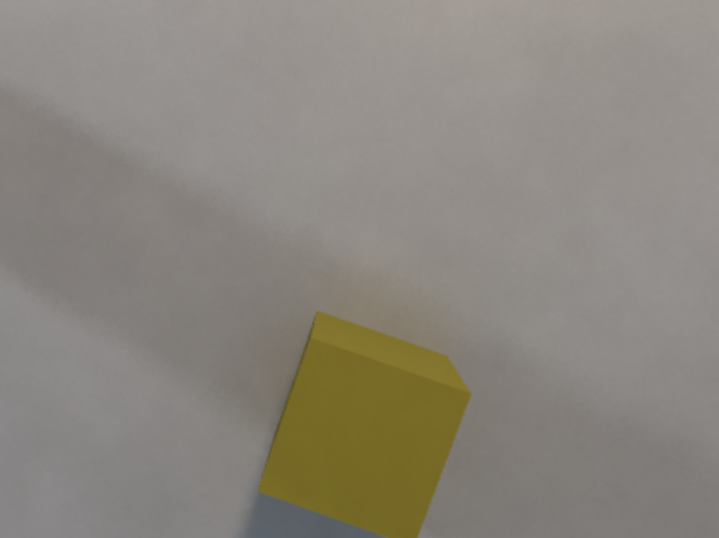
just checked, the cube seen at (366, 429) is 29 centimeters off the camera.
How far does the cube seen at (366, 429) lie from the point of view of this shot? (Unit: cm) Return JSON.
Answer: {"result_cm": 29}
